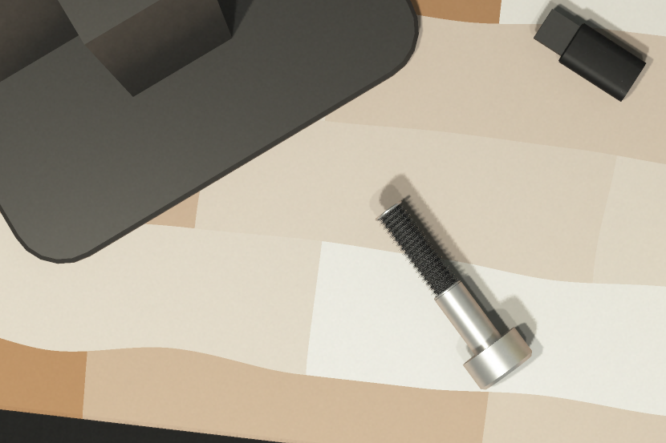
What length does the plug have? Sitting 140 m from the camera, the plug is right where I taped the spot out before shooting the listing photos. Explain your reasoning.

140 m can't be right, so I'll go by the picture.
Depth ≈ 143.1 cm
Opposite edges: (543, 24), (633, 82)
Size in the image = √((633 − 543)² + (82 − 24)²) = 107 px
Focal length ≈ 3000 px
Real size = depth × size in the image ÷ focal length = 143.1 × 107 ÷ 3000 = 5.1 cm
